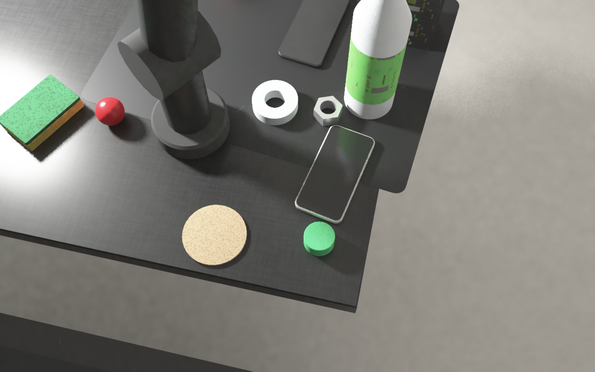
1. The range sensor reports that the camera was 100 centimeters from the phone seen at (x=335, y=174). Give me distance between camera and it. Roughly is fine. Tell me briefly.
It's 100 centimeters, as stated.
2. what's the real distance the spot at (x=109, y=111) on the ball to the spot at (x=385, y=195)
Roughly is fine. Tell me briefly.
It comes to 107 centimeters.
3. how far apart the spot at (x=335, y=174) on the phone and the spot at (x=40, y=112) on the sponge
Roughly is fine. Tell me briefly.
Straight line: 50 centimeters.
